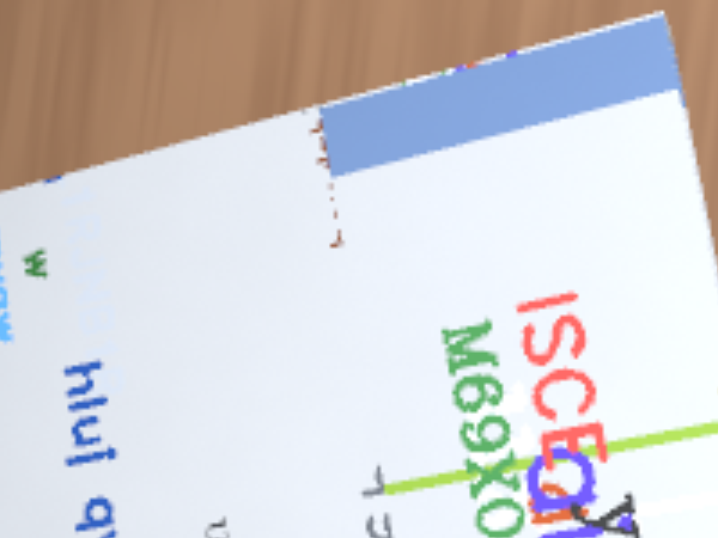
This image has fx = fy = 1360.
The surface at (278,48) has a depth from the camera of 243 mm.
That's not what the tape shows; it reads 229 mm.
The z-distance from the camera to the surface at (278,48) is 229 mm.
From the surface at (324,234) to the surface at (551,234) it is 35 mm.
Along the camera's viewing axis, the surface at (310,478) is 204 mm out.
